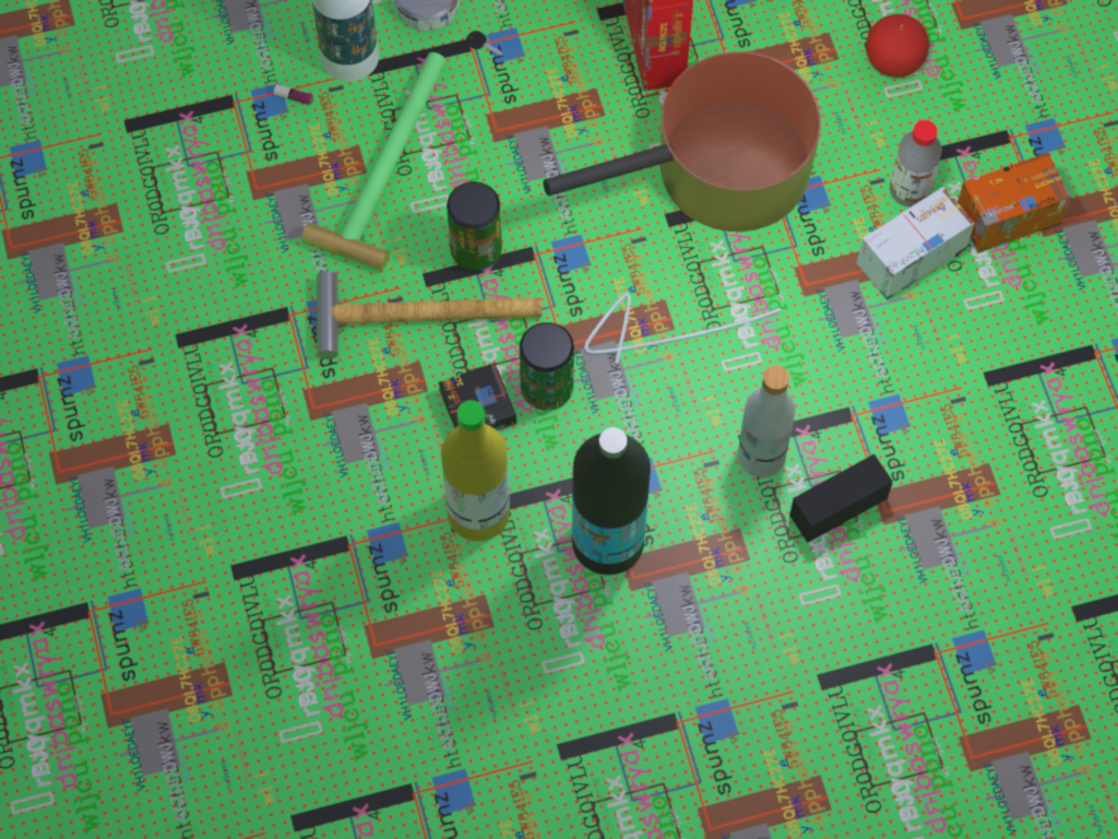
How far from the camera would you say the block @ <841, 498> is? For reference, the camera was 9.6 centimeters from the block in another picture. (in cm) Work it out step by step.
True span ≈ 12.5 cm
Endpoints: (795, 523), (886, 472)
Apparent span = √((886 − 795)² + (523 − 472)²) = 104 px
Focal length ≈ 2570 px
Depth = focal length × true span / apparent span = 2570 × 12.5 / 104 = 308.9 cm
